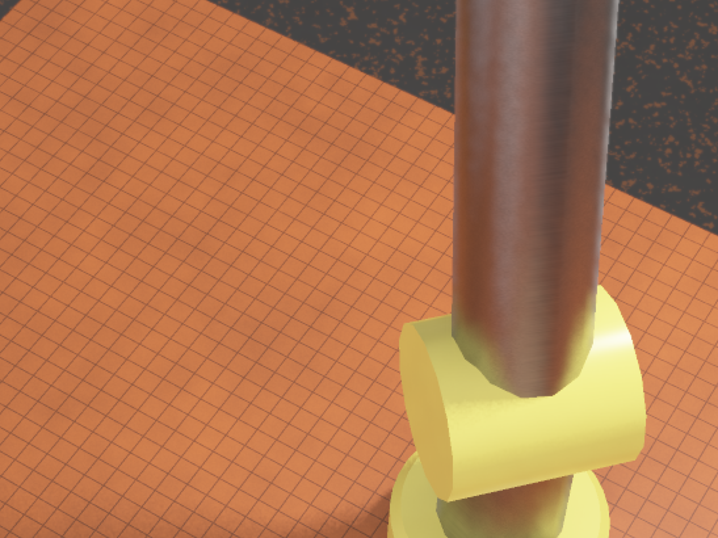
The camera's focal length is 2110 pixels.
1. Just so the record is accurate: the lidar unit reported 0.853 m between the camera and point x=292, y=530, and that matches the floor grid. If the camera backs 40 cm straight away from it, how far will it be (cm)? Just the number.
125.3
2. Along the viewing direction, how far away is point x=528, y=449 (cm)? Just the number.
73.2
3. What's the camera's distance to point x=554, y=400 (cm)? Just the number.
72.9
